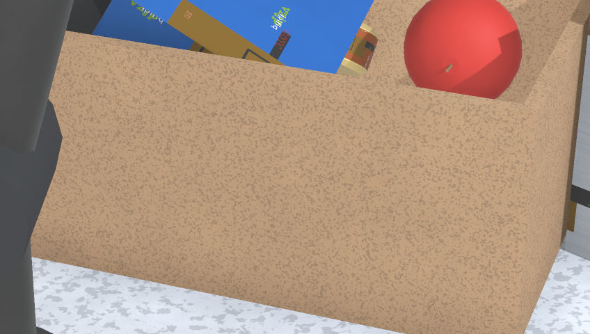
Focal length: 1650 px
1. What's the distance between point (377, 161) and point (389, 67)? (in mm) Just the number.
307
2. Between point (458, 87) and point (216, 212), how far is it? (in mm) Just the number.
202
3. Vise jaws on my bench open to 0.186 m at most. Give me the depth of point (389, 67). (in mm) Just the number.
1315
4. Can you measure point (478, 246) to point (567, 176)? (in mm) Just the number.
148
